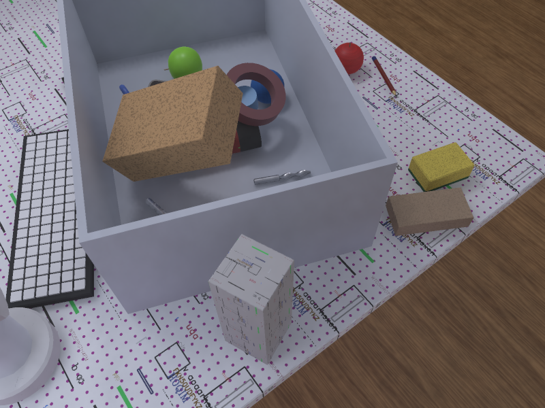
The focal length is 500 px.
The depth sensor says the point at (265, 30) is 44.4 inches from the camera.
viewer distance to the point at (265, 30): 44.4 inches
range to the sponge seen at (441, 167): 33.7 inches
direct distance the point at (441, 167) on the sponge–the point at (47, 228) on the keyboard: 26.5 inches
